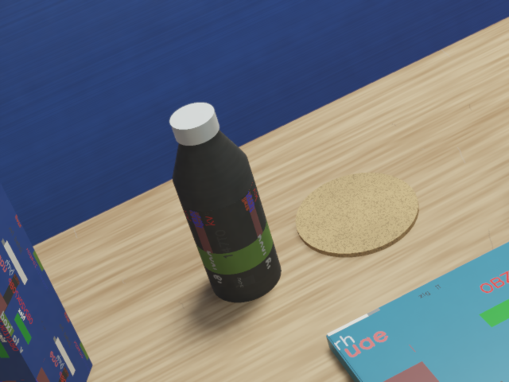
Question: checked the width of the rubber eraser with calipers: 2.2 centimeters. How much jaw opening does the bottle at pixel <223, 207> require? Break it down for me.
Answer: Depth ≈ 65.4 cm
Endpoints: (184, 214), (257, 190)
Apparent span = √((257 - 184)² + (214 - 190)²) = 77 px
Focal length ≈ 960 px
Physical span = depth × apparent span / focal length = 65.4 × 77 / 960 = 5.2 cm
